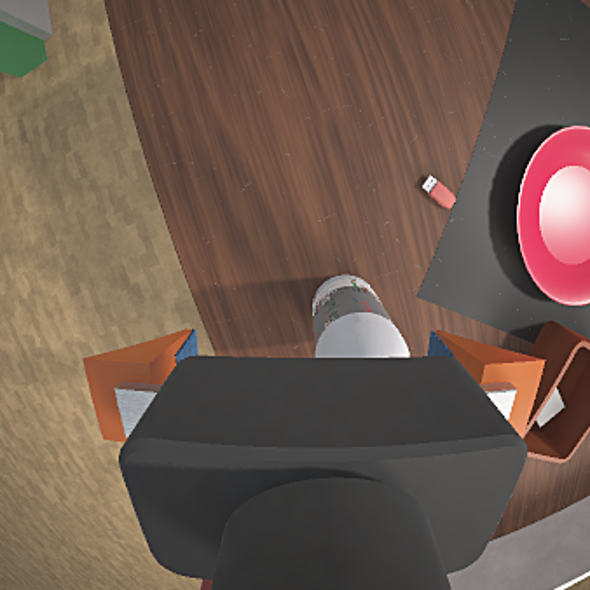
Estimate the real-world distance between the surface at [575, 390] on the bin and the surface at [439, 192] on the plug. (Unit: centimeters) 32.4 centimetres.
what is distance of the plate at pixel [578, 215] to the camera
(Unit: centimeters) 32.8 centimetres.
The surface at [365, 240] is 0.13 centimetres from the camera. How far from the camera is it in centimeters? It looks closer to 34.9 centimetres, so I'd double-check that 0.13 centimetres.
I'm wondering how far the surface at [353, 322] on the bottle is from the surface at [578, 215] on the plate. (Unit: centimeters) 30.9 centimetres.
